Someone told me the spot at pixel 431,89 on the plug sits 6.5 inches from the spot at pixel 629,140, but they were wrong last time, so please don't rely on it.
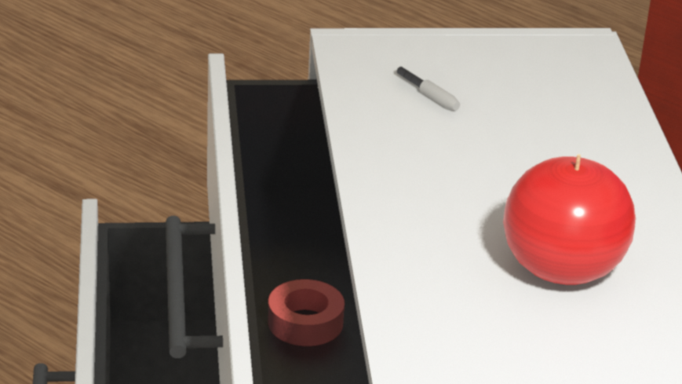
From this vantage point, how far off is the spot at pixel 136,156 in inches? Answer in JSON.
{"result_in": 135.3}
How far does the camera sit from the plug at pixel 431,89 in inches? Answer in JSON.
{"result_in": 52.1}
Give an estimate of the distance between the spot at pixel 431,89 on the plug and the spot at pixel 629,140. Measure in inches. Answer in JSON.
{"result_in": 5.9}
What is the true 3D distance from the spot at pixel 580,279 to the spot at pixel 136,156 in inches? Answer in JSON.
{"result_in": 94}
